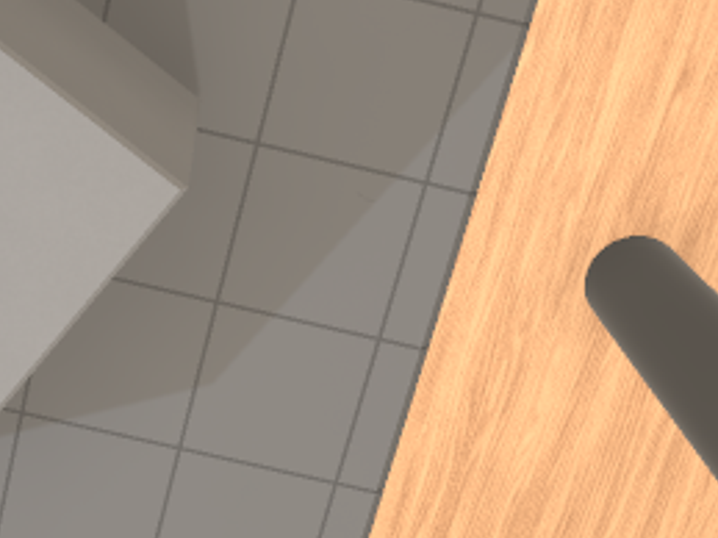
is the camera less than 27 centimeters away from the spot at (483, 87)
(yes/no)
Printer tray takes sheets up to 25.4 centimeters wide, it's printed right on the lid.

yes

